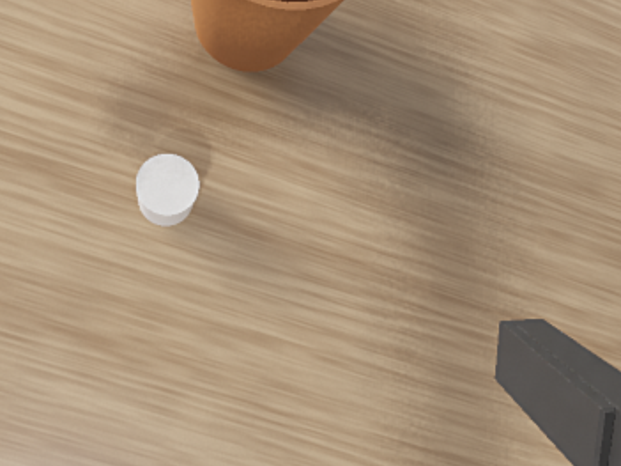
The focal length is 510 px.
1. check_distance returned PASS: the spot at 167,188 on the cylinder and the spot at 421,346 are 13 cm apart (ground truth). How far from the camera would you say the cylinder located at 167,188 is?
That's 18.2 cm.
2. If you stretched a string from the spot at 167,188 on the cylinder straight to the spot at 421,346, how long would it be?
I get 13 cm.
